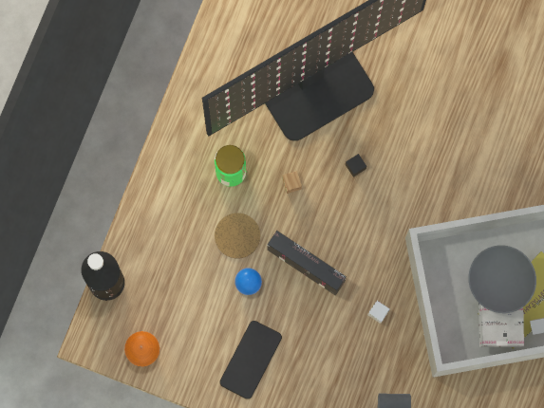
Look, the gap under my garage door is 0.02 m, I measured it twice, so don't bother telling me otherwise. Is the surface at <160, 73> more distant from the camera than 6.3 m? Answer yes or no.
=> no
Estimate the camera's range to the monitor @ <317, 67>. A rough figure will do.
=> The monitor @ <317, 67> has a depth from the camera of 4.2 m.
